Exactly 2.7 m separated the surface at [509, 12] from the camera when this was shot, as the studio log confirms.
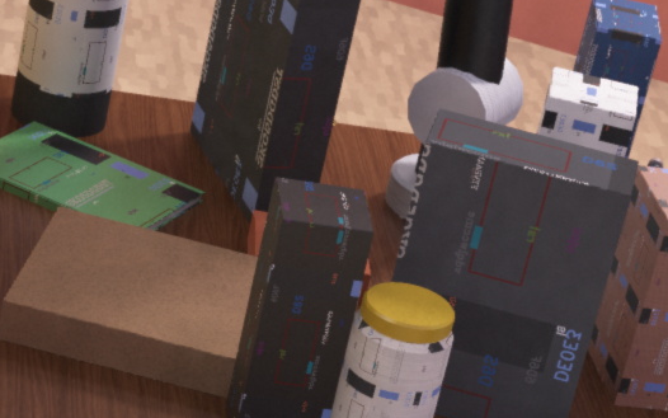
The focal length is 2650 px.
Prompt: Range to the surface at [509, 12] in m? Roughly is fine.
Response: Measured from the camera, the surface at [509, 12] is 2.7 m away.

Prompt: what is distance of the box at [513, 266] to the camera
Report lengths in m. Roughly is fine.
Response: Seen from the camera, the box at [513, 266] lies at a depth of 2.3 m.

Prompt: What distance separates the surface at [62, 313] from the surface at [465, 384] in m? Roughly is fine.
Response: The distance from the surface at [62, 313] to the surface at [465, 384] is 0.4 m.

